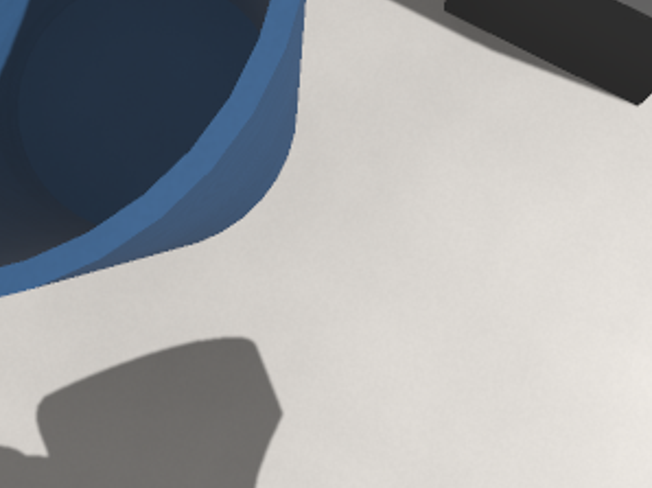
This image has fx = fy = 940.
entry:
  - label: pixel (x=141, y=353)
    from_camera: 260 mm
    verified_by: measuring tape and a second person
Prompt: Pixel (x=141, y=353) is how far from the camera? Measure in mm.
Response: 260 mm from the camera.

